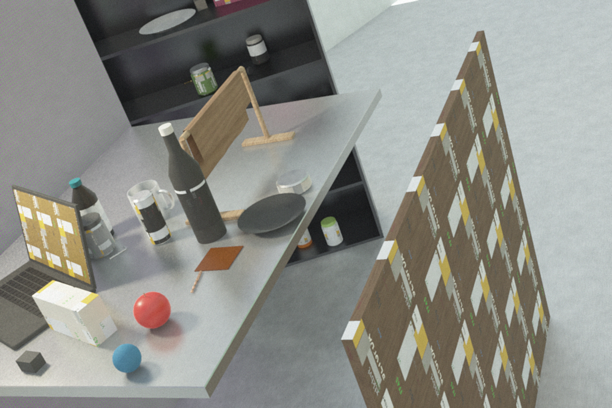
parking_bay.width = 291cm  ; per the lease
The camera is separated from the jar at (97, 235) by 216cm.
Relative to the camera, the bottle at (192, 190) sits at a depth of 201cm.
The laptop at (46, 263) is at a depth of 221cm.
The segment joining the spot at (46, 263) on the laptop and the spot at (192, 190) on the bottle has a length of 48cm.
